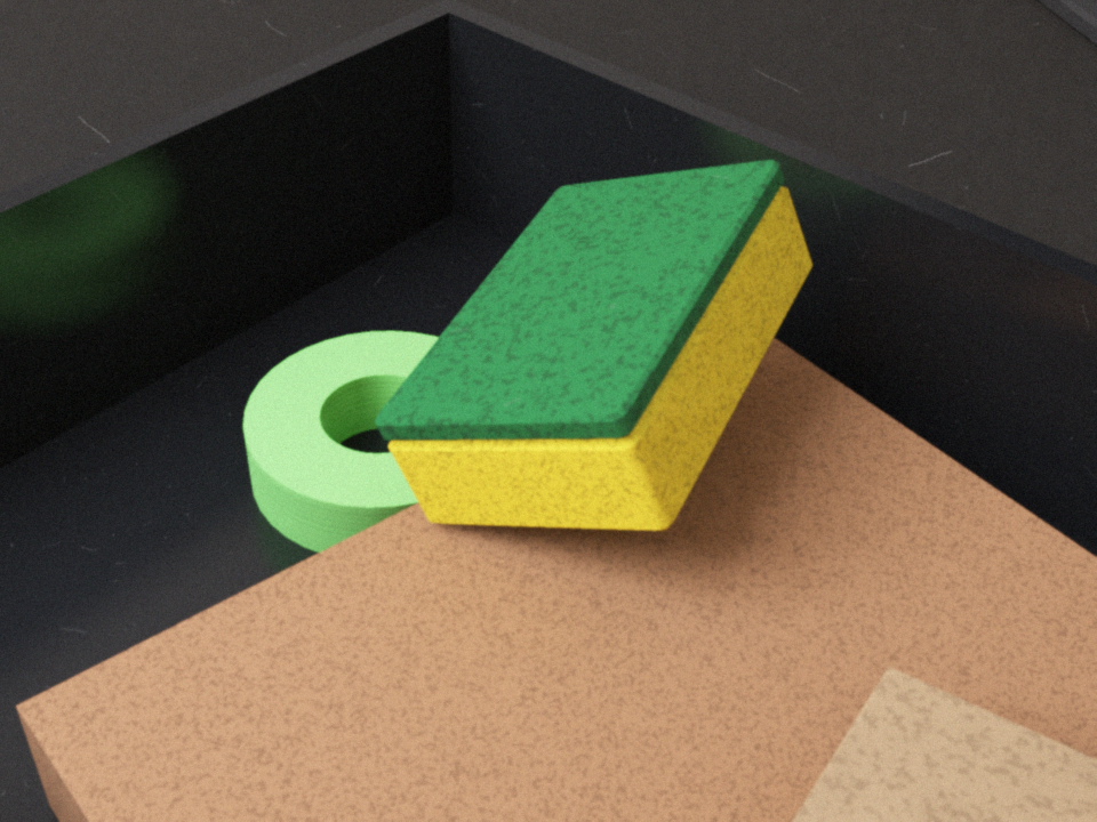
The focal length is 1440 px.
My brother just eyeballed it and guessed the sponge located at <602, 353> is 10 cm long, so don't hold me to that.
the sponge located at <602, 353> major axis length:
10.9 cm
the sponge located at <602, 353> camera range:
29.4 cm
